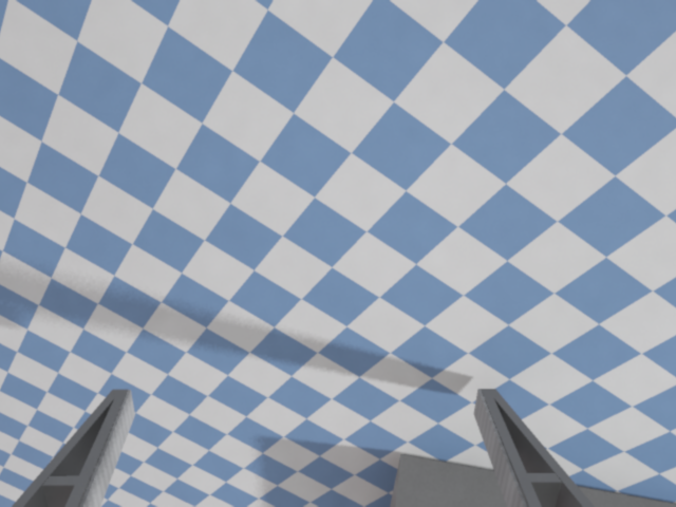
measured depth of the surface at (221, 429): 166 mm
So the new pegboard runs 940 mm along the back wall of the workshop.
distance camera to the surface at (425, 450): 156 mm
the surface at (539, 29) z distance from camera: 86 mm
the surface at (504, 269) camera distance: 114 mm
